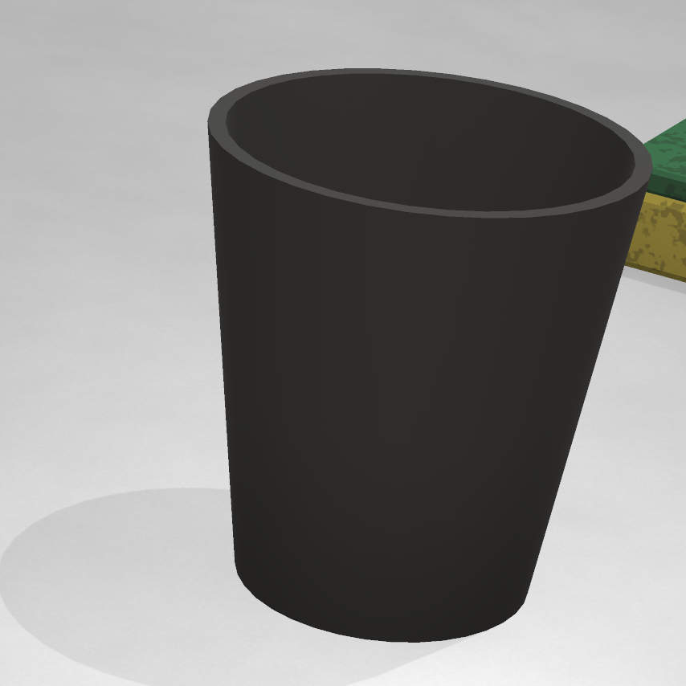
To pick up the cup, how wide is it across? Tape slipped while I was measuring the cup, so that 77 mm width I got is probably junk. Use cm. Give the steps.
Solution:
Distance from the camera ≈ 50.9 cm
Edge pixels: (219, 298), (582, 405)
Size in pixels = √((582 - 219)² + (405 - 298)²) = 378 px
Focal length ≈ 2980 px
Actual size = distance from the camera × size in pixels / focal length = 50.9 × 378 / 2980 = 6.5 cm
